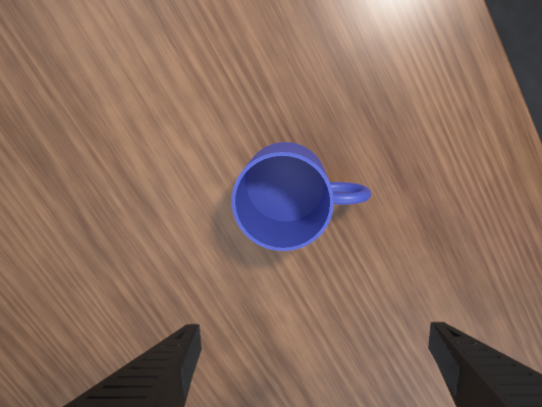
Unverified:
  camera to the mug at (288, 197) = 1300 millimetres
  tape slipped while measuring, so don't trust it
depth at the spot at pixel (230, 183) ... 396 millimetres.
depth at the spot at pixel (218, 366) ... 456 millimetres.
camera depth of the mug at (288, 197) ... 392 millimetres.
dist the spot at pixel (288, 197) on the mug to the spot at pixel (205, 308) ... 163 millimetres.
